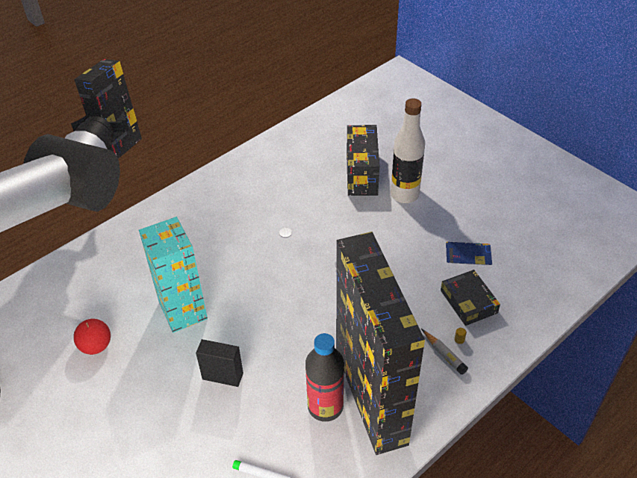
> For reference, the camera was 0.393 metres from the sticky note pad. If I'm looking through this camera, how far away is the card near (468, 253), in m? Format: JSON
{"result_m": 1.446}
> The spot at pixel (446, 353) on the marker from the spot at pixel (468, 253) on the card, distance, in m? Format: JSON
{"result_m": 0.25}
